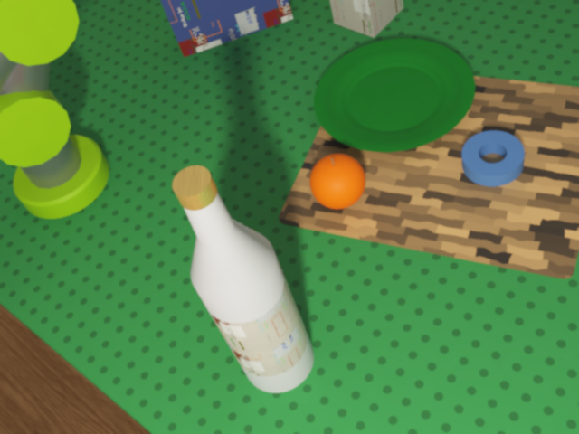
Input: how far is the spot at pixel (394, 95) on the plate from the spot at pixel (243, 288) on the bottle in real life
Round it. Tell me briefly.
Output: roughly 46 centimetres
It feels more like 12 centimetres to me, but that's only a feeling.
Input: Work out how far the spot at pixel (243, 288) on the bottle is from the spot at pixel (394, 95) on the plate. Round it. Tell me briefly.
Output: The distance is about 46 centimetres.
